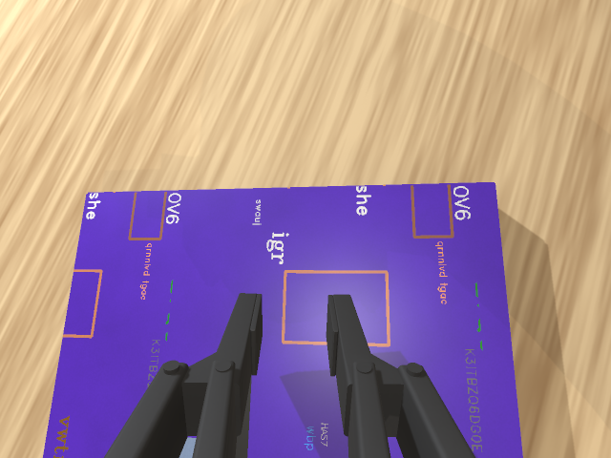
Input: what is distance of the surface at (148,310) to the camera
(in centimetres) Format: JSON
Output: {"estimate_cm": 18.9}
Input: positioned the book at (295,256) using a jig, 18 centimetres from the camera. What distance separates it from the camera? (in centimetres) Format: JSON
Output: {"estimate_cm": 18}
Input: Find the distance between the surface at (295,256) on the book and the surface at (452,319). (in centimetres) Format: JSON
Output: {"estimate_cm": 7.3}
